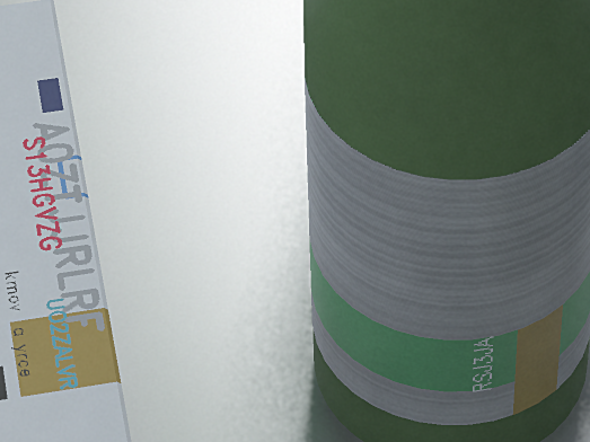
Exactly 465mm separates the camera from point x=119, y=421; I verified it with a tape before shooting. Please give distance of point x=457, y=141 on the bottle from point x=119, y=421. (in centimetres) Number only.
7.4
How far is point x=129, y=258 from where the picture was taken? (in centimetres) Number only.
53.6
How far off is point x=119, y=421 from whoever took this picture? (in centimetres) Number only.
46.5
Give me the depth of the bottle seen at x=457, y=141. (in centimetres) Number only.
43.8
